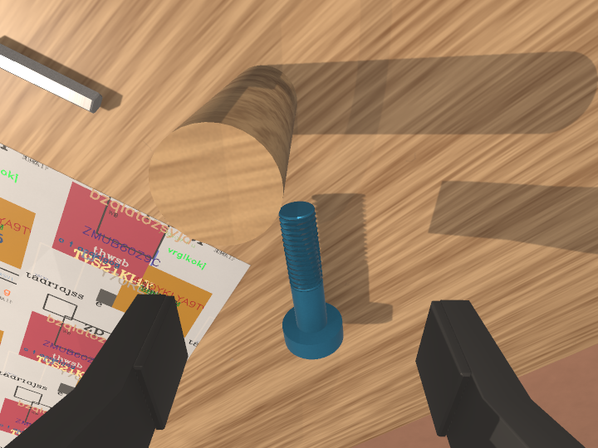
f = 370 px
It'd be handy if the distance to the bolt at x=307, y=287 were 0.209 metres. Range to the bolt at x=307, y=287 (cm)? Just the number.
16.5
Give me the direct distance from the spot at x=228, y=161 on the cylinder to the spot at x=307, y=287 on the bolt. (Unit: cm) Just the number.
10.5
